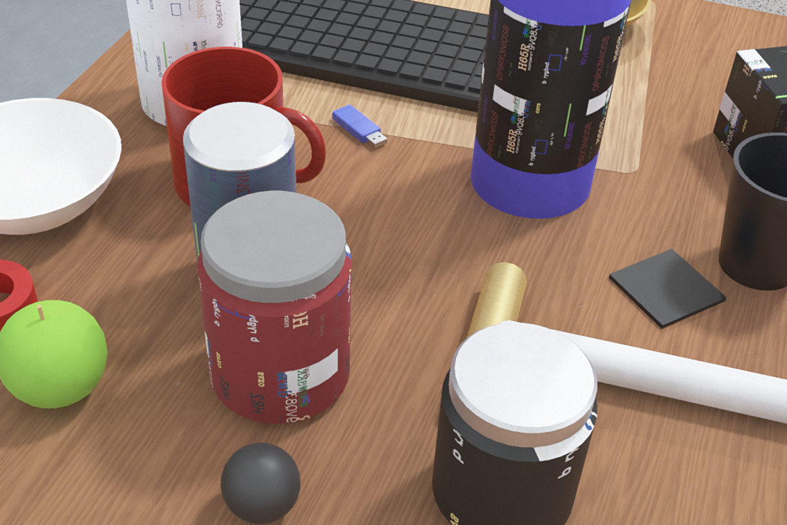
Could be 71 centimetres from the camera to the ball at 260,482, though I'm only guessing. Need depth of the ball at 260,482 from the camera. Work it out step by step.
Real size ≈ 4.1 cm
Edge pixels: (221, 483), (300, 483)
Size in the image = 300 − 221 = 79 px
Focal length ≈ 1080 px
Depth = focal length × real size / size in the image = 1080 × 4.1 / 79 = 56.1 cm
